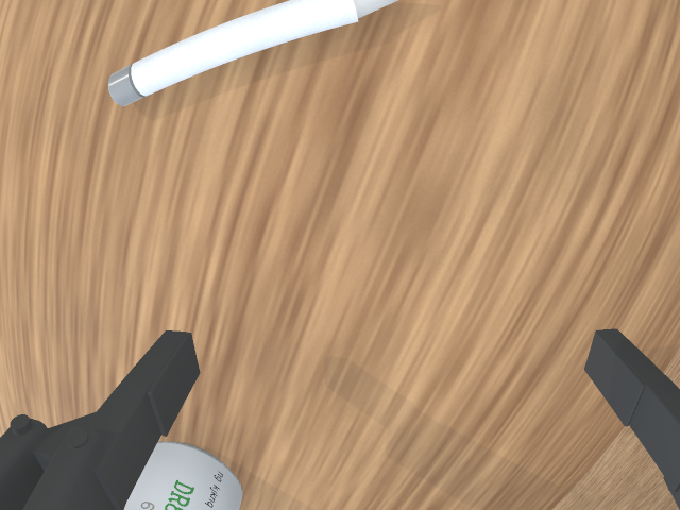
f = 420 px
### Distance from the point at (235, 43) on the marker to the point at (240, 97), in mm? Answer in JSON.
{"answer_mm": 19}

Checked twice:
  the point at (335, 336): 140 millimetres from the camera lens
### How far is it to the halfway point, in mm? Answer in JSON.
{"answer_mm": 70}

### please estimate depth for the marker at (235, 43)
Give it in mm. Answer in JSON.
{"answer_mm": 100}

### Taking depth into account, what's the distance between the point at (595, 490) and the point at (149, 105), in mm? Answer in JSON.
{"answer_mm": 1768}

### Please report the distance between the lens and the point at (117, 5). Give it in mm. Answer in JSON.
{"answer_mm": 105}

